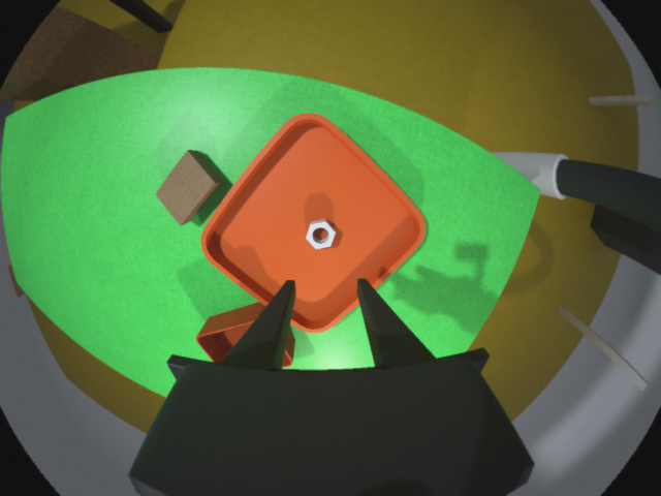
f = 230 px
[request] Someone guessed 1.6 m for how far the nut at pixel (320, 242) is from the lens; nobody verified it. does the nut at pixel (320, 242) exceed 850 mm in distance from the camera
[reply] no
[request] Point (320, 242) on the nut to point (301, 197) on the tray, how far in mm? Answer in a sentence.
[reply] As the crow flies, point (320, 242) on the nut to point (301, 197) on the tray is 61 mm.
